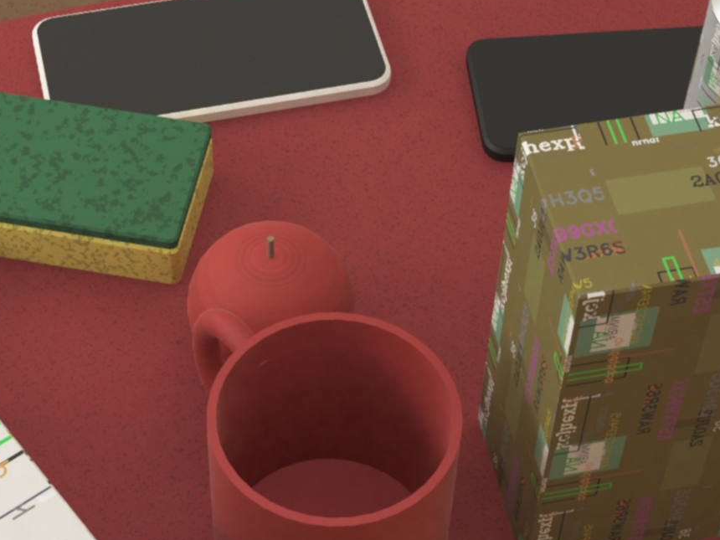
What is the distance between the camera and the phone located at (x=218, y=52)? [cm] Roughly 81.2 centimetres.
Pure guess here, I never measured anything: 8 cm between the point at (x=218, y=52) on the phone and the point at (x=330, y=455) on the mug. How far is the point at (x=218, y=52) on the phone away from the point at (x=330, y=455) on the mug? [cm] Estimated: 21 centimetres.
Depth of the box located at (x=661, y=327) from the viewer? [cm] Somewhere near 56.4 centimetres.
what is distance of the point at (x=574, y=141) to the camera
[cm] Looks like 58 centimetres.
